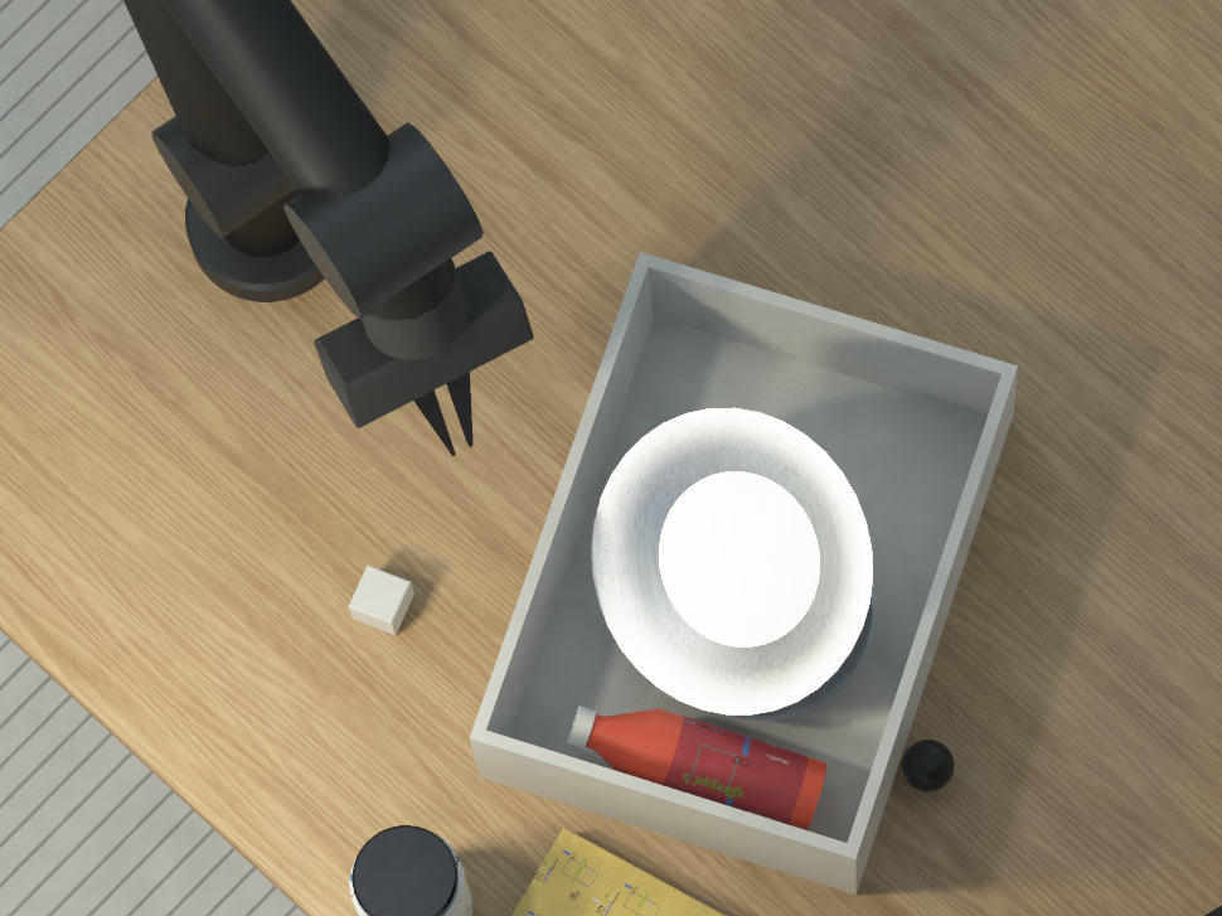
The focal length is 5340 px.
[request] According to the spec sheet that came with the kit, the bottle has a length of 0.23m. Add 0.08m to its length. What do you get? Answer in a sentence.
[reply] Going by the figure you gave, it's 0.31m.
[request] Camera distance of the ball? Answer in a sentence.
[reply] That's 4.86m.
